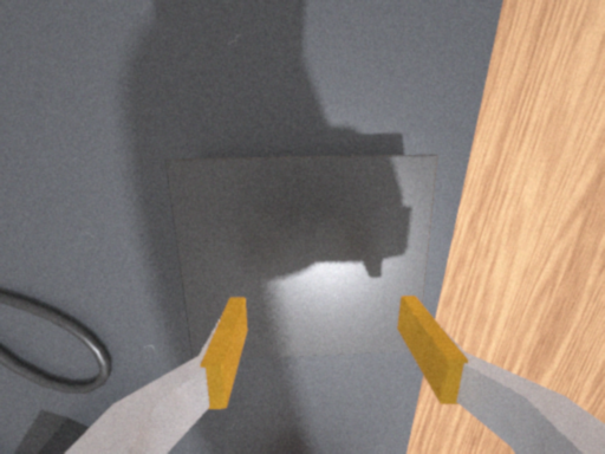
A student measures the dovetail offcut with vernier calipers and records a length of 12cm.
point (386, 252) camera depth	12.6cm
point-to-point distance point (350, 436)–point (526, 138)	22.6cm
